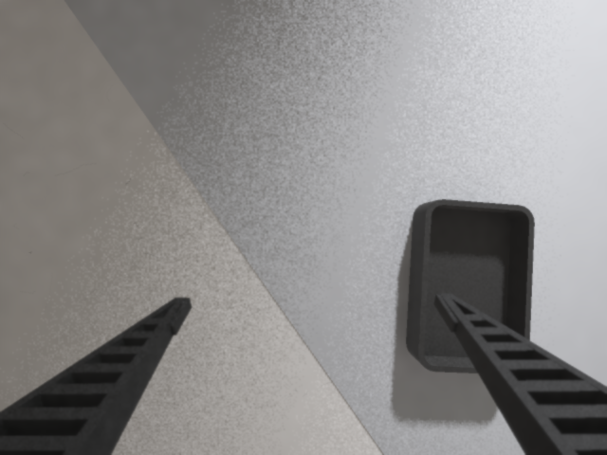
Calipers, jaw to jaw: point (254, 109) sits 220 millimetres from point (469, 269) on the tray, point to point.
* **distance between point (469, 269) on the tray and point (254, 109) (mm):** 220
